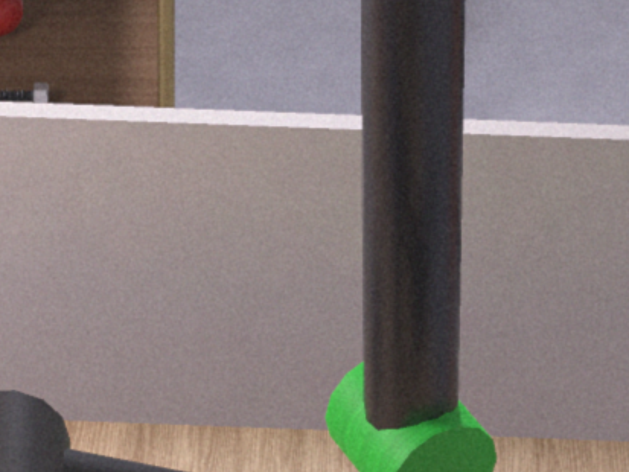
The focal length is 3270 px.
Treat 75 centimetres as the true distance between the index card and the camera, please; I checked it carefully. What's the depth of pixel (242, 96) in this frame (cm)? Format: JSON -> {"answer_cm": 454}
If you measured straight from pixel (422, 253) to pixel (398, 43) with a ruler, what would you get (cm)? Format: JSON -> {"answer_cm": 18}
